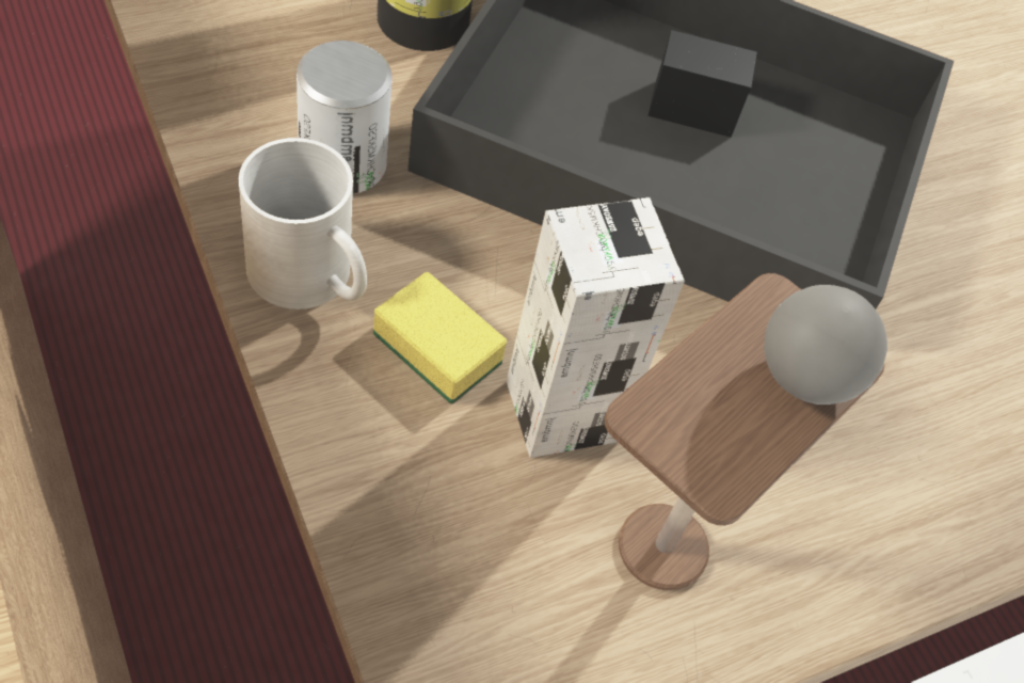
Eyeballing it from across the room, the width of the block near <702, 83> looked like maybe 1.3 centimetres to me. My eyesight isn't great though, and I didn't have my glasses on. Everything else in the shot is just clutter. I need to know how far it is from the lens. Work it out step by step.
True size ≈ 8.0 cm
Opposite edges: (659, 72), (746, 95)
Size in the image = √((746 - 659)² + (95 - 72)²) = 90 px
Focal length ≈ 1230 px
Distance = focal length × true size / size in the image = 1230 × 8.0 / 90 = 109.3 cm
